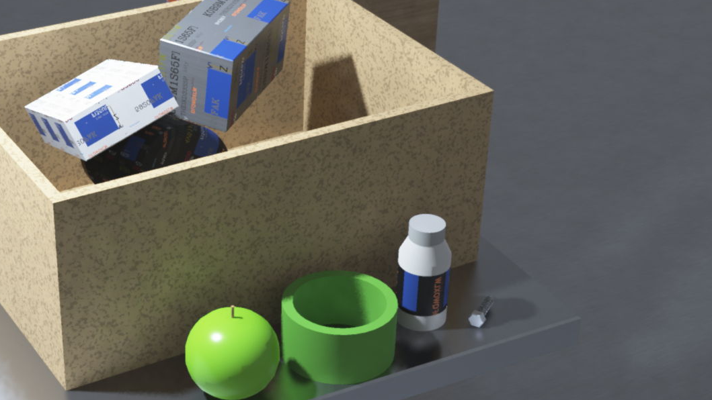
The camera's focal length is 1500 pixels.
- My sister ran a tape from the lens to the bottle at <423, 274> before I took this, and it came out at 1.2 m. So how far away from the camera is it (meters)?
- 1.2 m from the camera.
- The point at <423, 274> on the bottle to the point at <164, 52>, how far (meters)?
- It comes to 0.3 m.
